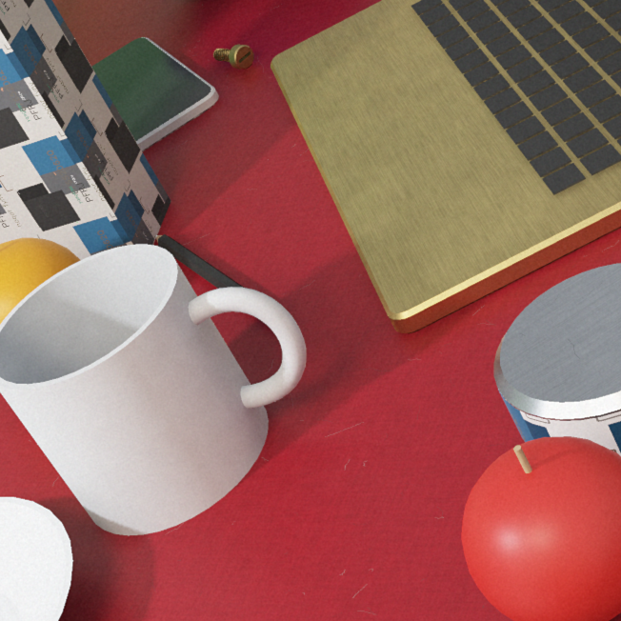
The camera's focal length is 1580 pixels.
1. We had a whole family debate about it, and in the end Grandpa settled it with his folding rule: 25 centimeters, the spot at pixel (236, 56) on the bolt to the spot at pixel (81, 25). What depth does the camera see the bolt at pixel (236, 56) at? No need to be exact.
99 centimeters from the camera.
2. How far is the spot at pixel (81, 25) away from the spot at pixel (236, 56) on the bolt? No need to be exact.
The stated value is 25 centimeters.
